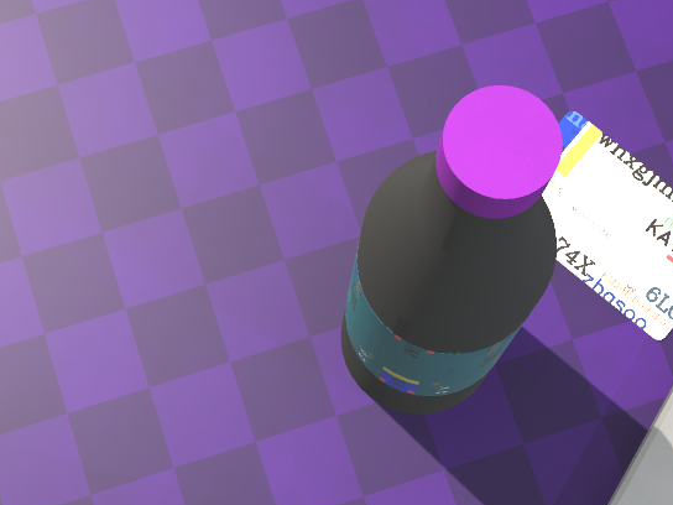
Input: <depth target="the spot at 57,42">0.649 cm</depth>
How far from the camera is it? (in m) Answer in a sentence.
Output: That 0.649 cm doesn't fit this picture. I'd estimate 0.649m.
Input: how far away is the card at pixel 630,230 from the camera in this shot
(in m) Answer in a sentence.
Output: It's about 0.637m away.
